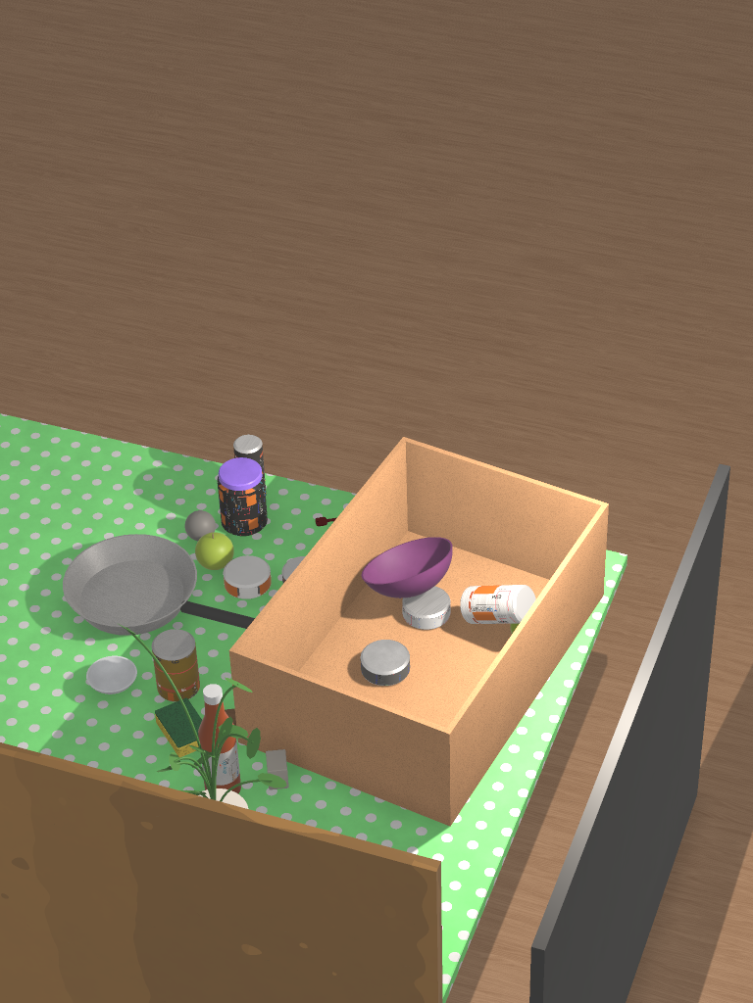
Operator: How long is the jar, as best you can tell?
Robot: Approximately 14 cm.
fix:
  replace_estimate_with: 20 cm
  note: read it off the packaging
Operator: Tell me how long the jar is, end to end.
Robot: 20 cm.
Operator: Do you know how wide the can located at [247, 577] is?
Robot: Approximately 11 cm.
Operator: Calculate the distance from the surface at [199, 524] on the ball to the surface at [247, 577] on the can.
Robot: Approximately 22 cm.
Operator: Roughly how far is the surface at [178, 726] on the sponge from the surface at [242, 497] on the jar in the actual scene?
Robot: Approximately 71 cm.
